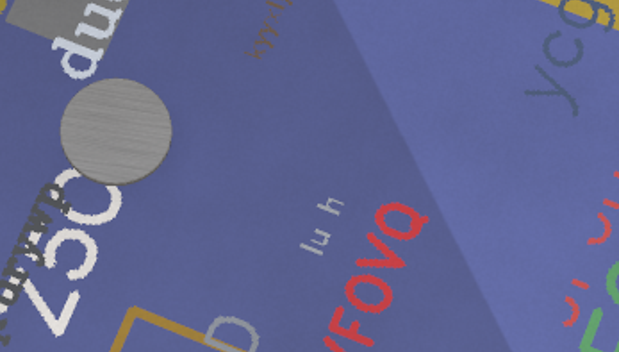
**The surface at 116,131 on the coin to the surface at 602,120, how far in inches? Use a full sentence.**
From the surface at 116,131 on the coin to the surface at 602,120 it is 4.1 in.

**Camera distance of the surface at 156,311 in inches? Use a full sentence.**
Measured from the camera, the surface at 156,311 is 24.4 in away.

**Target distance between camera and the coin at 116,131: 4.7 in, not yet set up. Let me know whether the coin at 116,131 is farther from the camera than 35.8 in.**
No

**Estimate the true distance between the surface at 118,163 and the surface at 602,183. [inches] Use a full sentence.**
The distance from the surface at 118,163 to the surface at 602,183 is 4 in.

